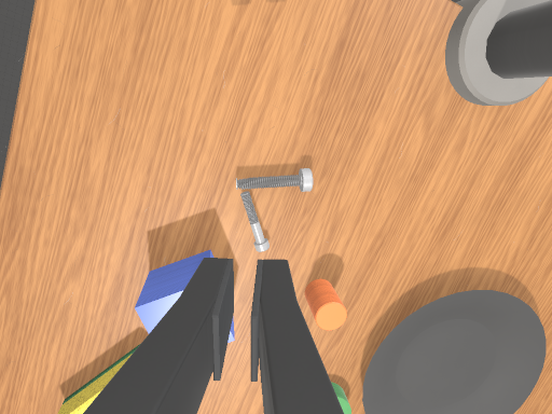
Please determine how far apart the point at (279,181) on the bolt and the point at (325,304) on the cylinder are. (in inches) Roughly 4.3 in
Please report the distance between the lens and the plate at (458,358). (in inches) Roughly 14.9 in
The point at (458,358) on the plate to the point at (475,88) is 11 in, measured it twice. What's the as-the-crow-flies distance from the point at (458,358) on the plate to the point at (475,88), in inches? 11 in
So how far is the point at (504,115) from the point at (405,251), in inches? Roughly 5.8 in
